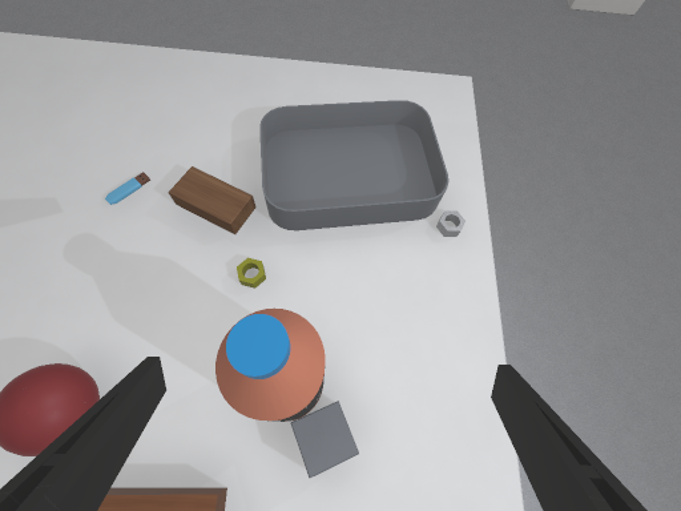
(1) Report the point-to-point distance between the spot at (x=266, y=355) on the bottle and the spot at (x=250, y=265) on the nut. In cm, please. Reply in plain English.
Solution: Around 20.8 cm.
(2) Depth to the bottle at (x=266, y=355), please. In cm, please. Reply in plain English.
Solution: Close to 17.2 cm.
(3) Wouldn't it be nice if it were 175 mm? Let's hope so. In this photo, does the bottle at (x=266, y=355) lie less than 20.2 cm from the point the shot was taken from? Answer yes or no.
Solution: Yes.
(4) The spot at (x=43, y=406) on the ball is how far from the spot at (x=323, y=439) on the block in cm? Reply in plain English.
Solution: My estimate is 20.3 cm.
